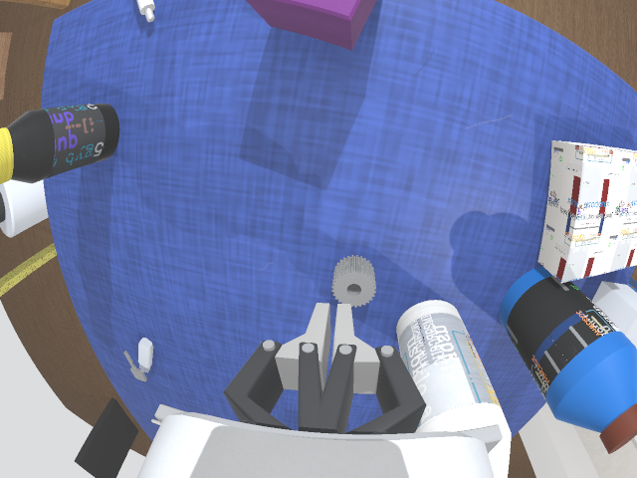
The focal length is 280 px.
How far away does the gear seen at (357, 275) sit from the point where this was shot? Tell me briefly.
Close to 15.5 centimeters.
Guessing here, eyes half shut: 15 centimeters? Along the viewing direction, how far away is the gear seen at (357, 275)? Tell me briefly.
I'd estimate 15.5 centimeters.
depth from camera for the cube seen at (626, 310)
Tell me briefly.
The camera is 11.9 centimeters from the cube seen at (626, 310).
